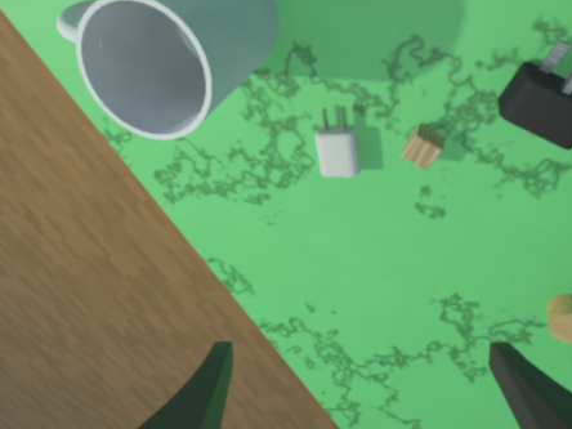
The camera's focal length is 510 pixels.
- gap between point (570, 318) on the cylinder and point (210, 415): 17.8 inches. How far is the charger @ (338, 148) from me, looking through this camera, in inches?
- around 18.7 inches
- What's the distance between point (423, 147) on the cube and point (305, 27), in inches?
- around 5.8 inches
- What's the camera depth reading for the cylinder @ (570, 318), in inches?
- around 19.7 inches
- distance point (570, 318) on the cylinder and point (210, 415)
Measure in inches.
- 17.8 inches
